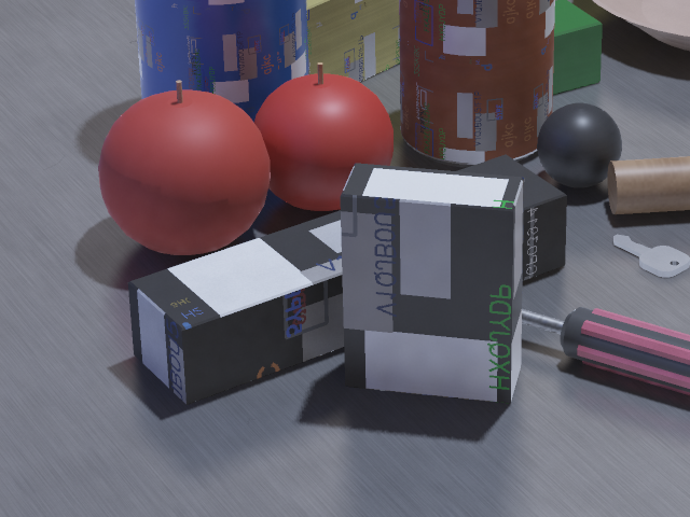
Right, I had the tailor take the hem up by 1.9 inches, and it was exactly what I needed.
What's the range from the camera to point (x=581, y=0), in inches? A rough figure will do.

Point (x=581, y=0) sits 52 inches from the camera.

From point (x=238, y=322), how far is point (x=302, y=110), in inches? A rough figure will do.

Measured point to point, point (x=238, y=322) and point (x=302, y=110) are 6 inches apart.

